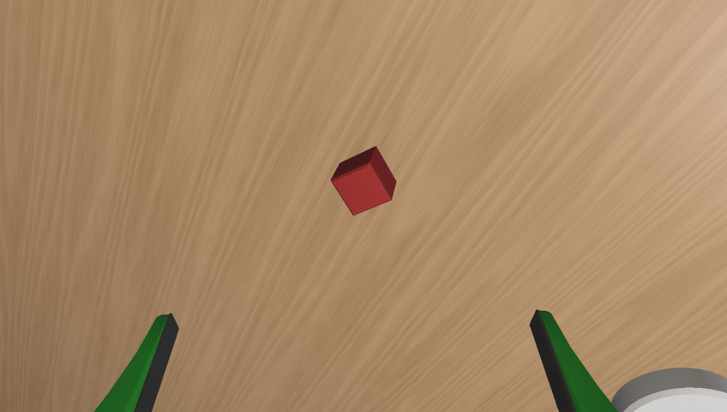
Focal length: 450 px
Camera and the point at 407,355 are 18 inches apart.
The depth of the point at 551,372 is 5.4 inches.
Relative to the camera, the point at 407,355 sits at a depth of 18 inches.
